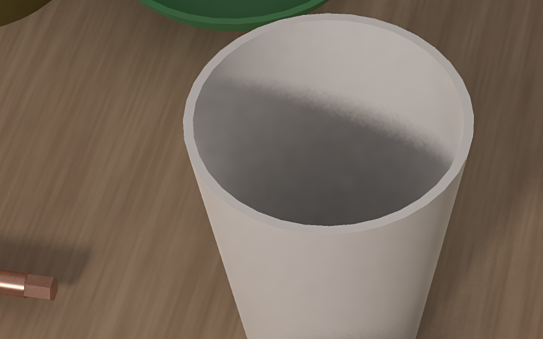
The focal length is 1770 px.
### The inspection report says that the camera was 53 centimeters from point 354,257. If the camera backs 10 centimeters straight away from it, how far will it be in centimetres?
63 centimeters

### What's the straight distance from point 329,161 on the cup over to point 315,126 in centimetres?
About 1.8 centimeters

